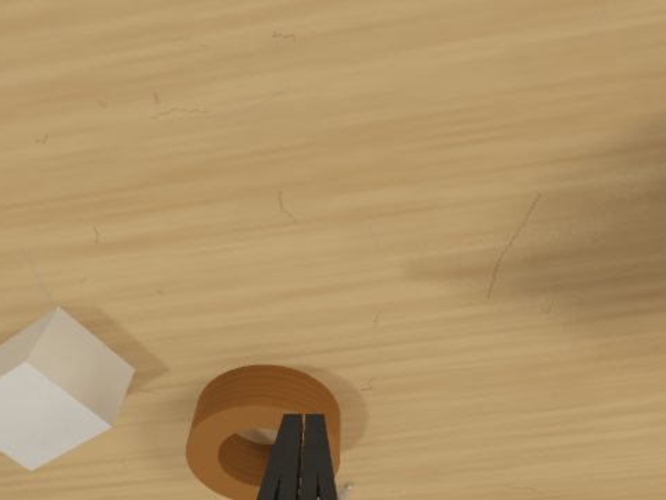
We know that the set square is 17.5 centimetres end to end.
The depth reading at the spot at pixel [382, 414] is 23.2 centimetres.
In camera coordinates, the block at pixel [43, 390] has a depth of 19.1 centimetres.
